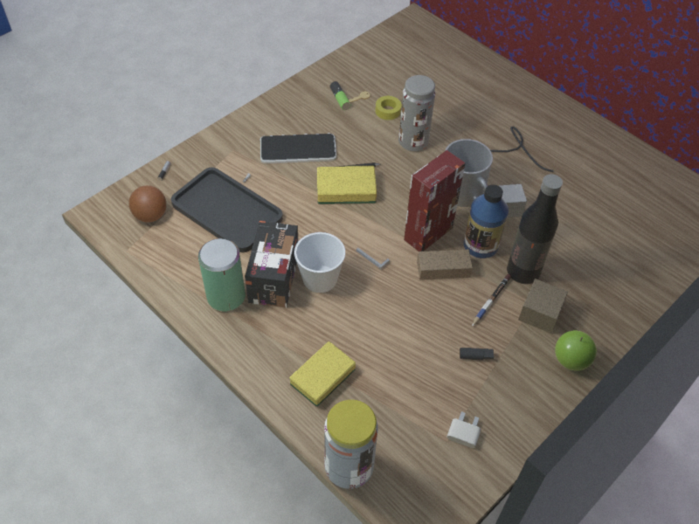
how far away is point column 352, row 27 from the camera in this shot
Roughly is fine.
323 centimetres.
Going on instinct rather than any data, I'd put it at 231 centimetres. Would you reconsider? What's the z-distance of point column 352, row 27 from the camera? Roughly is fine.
323 centimetres.
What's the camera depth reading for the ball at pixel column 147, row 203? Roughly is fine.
142 centimetres.
